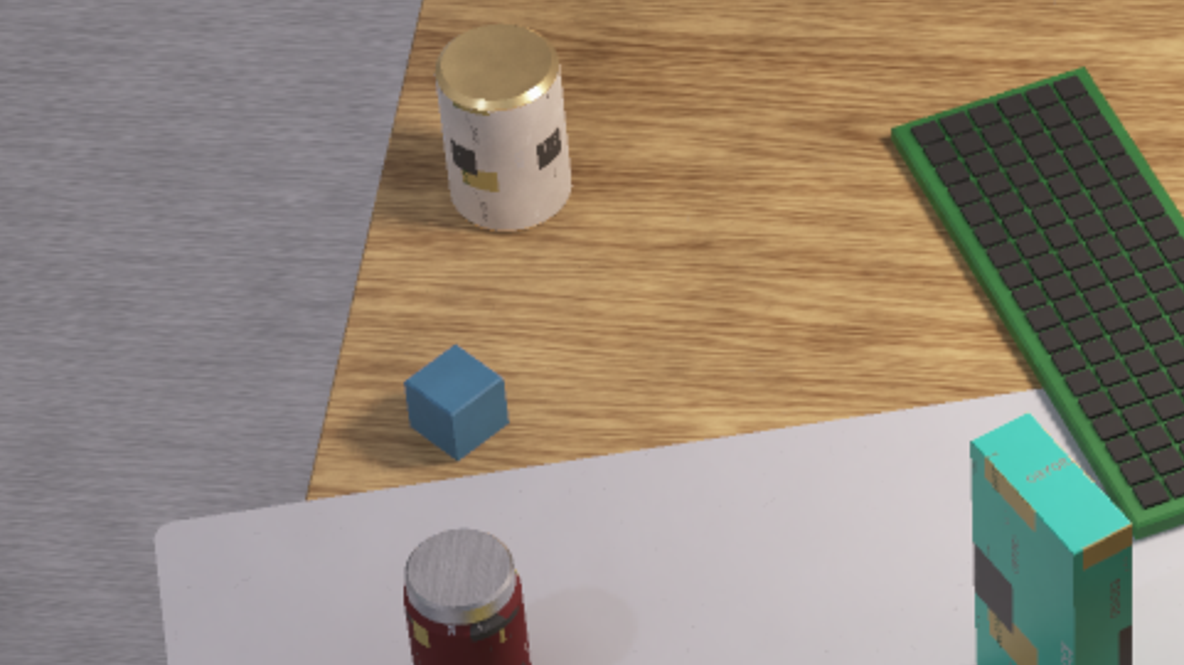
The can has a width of 7 cm.
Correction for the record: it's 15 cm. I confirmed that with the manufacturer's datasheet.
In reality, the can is 15 cm wide.
